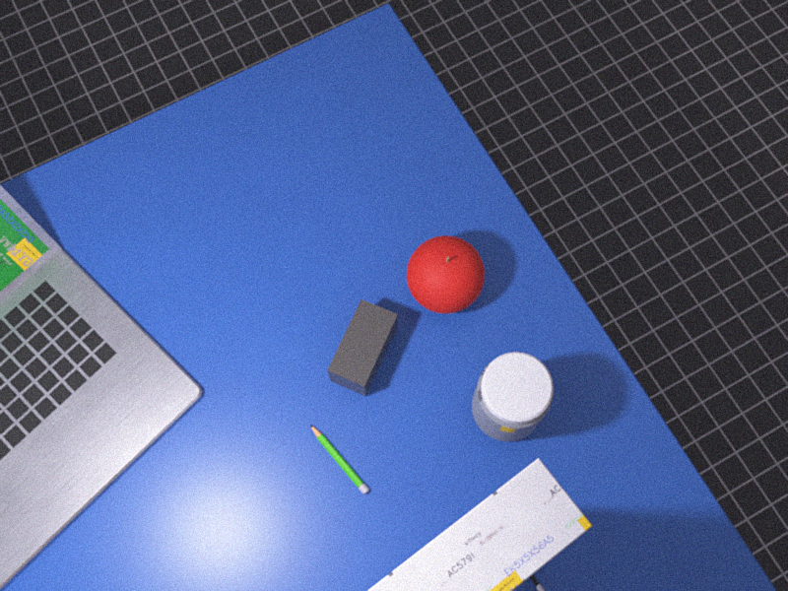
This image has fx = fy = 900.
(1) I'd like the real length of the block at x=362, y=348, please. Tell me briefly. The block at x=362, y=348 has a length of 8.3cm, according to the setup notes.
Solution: 8.3cm.
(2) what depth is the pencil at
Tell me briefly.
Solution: Depth: 85.8cm.
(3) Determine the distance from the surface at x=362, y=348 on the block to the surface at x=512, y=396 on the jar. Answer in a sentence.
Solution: I get 15.4cm.
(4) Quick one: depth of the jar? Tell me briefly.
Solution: Depth: 78.9cm.
